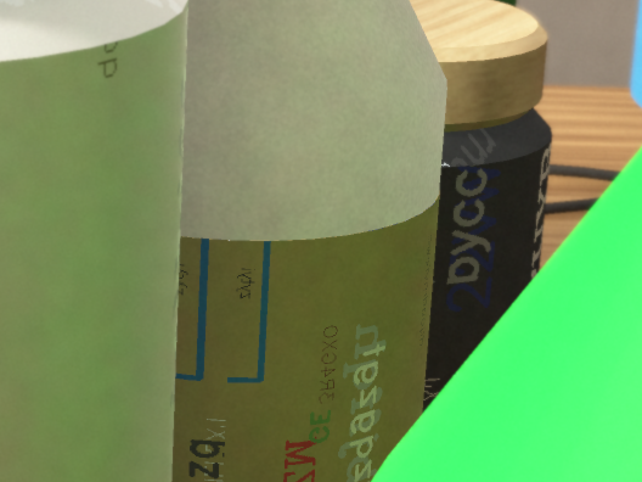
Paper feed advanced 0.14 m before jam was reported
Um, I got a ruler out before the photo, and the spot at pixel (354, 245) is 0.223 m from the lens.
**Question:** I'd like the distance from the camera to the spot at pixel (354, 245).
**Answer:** 0.223 m from the camera.

